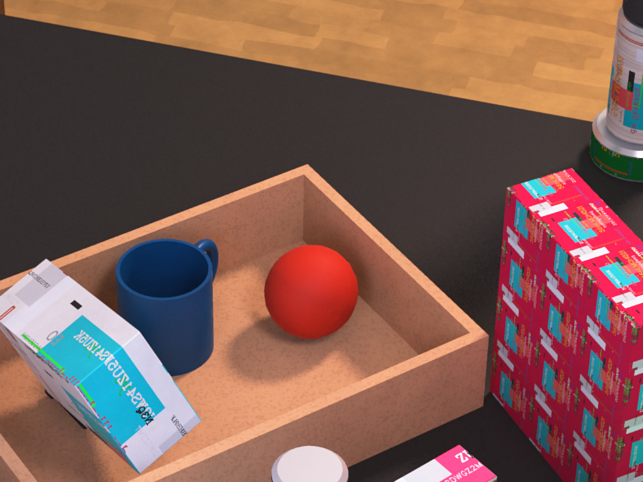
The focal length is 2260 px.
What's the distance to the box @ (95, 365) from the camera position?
around 161 cm

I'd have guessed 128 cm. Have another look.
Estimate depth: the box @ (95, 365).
around 161 cm

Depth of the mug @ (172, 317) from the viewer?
around 178 cm

